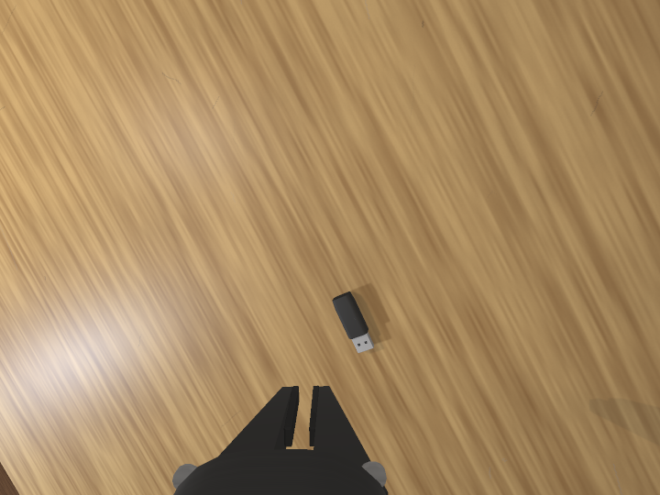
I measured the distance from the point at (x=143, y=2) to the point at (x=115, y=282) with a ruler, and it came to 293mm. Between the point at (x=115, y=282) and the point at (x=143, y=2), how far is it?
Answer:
293mm
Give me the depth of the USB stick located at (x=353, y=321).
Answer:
326mm
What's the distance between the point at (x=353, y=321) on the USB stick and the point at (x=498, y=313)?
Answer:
128mm
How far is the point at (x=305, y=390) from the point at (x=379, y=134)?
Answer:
266mm
